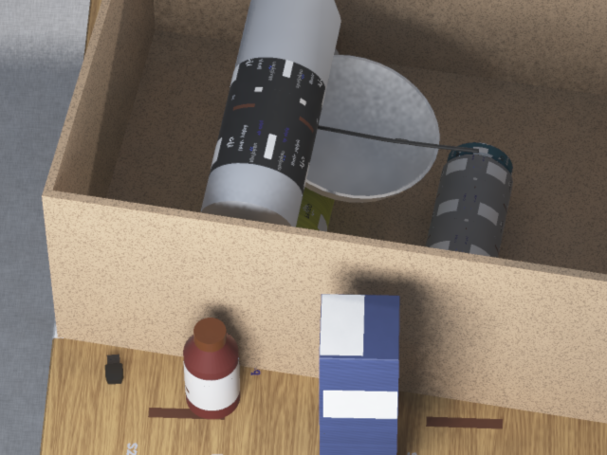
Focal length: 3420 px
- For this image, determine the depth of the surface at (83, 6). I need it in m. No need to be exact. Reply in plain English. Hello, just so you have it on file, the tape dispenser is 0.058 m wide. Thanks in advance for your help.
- The camera is separated from the surface at (83, 6) by 4.7 m.
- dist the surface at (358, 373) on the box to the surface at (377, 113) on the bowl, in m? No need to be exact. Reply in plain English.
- The direct distance between the surface at (358, 373) on the box and the surface at (377, 113) on the bowl works out to 0.4 m.
